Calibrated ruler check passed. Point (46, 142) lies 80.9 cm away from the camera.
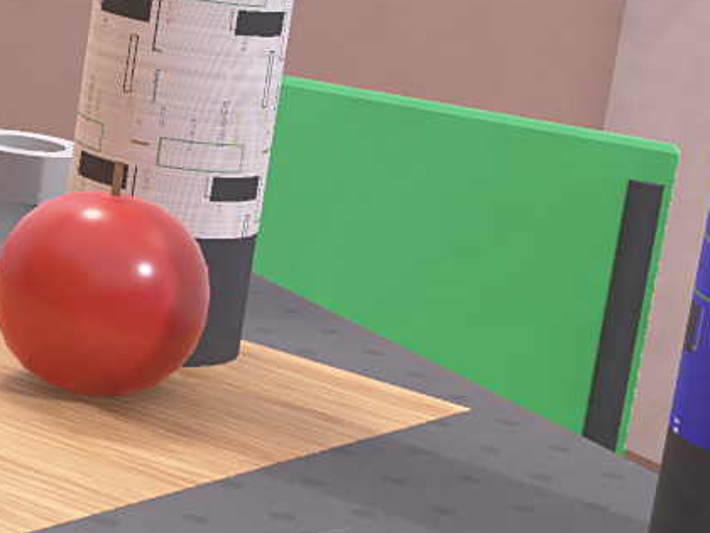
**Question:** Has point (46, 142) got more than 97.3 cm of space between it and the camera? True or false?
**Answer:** false

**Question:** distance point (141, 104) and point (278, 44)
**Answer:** 3.5 cm

